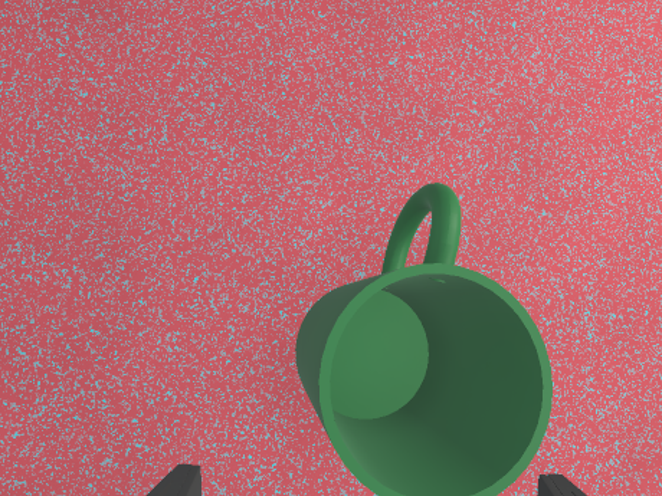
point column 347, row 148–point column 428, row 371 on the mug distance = 11.8 cm
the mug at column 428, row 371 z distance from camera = 23.4 cm
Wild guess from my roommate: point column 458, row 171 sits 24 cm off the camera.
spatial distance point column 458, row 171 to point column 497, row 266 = 5.4 cm
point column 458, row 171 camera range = 25.6 cm
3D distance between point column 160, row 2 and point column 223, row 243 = 13 cm
